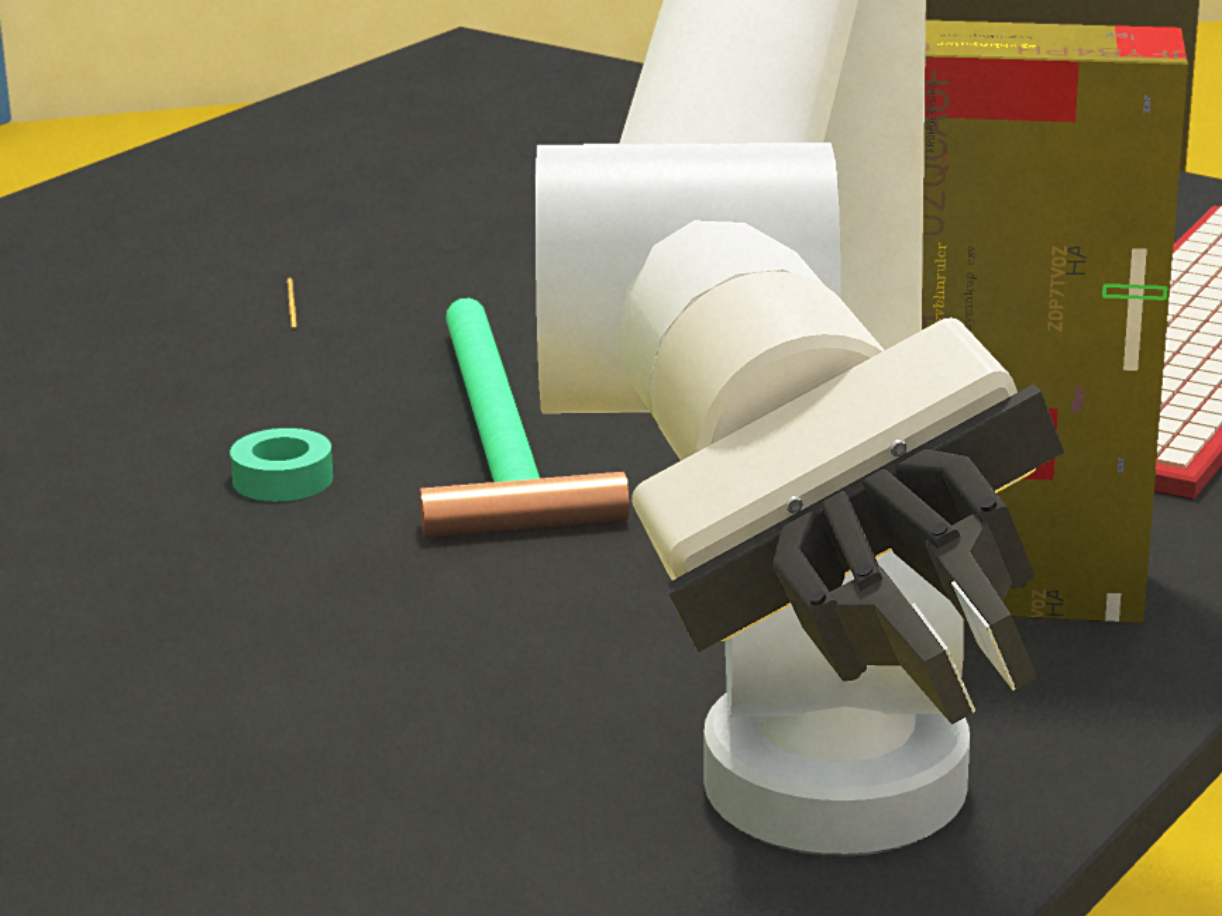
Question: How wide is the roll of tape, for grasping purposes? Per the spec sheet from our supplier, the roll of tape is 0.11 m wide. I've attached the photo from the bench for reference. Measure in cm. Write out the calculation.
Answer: True size ≈ 11.0 cm, as given
There's nothing to calculate: the width is 11.0 cm.
